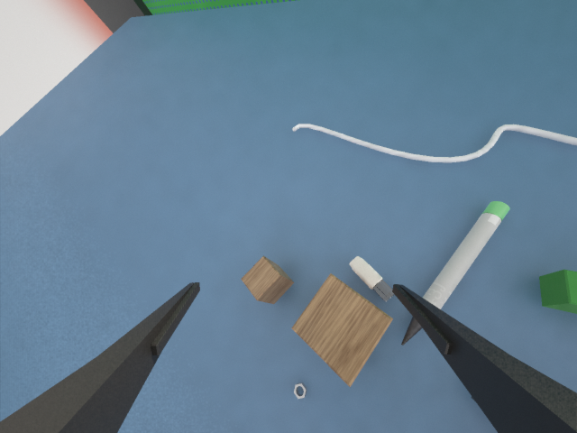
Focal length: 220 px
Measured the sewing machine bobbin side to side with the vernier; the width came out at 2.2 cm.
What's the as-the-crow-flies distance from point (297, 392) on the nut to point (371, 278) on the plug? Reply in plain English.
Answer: Roughly 11.7 cm.
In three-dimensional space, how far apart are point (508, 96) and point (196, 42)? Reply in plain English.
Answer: Approximately 71.4 cm.
